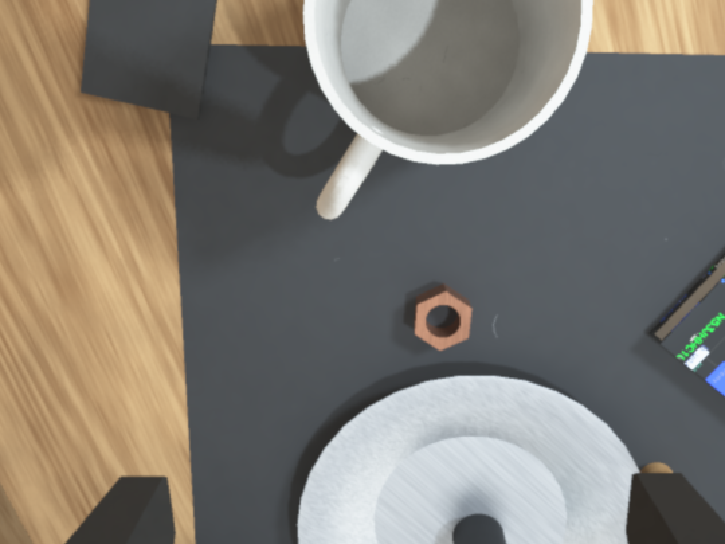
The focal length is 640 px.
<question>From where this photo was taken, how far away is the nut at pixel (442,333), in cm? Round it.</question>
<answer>roughly 31 centimetres</answer>
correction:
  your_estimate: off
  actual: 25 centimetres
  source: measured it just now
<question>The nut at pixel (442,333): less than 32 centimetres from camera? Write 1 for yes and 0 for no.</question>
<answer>1</answer>
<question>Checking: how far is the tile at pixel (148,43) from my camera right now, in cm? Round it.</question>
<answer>roughly 23 centimetres</answer>
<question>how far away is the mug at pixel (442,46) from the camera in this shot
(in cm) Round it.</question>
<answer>roughly 22 centimetres</answer>
